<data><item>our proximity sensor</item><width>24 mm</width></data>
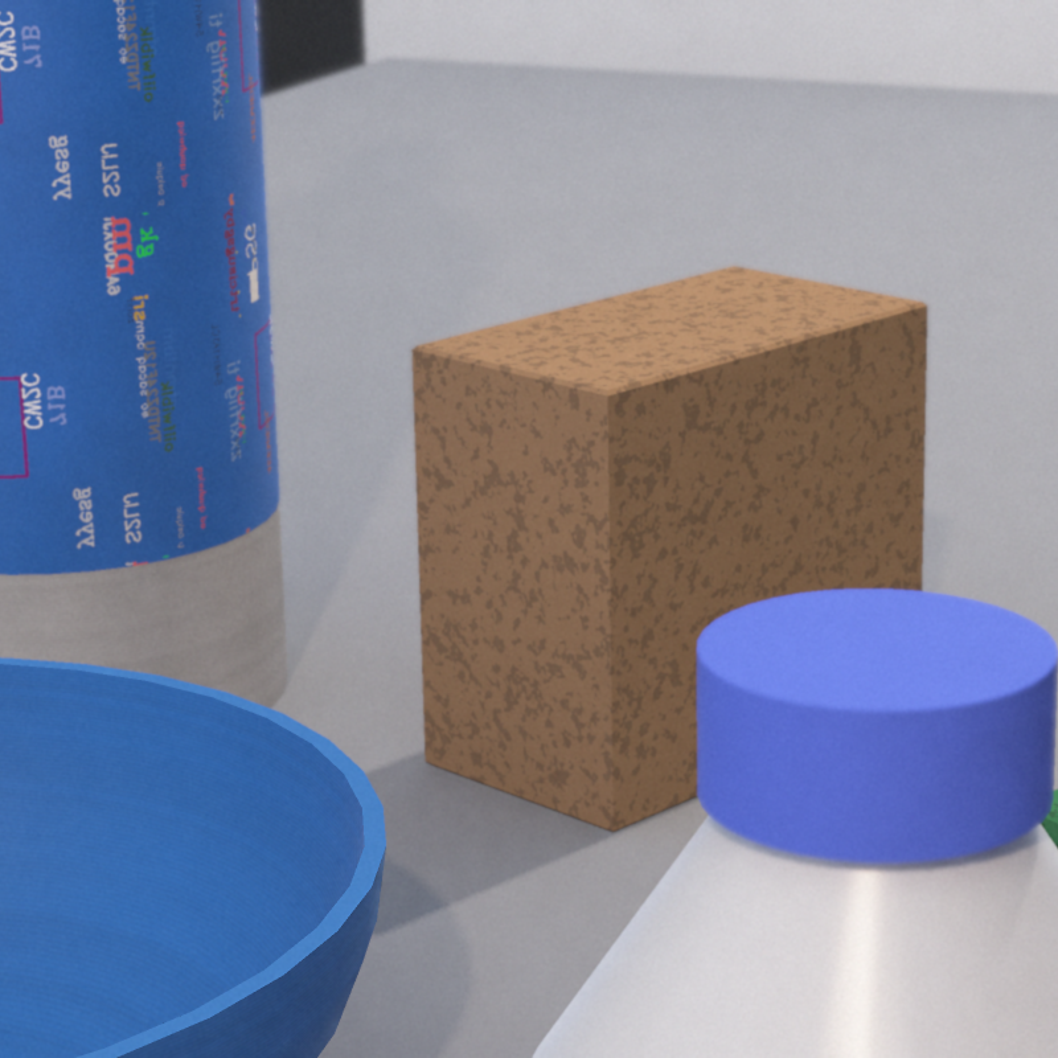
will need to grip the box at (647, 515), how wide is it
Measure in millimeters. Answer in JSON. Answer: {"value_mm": 104}
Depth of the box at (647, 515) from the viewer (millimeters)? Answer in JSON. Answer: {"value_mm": 546}
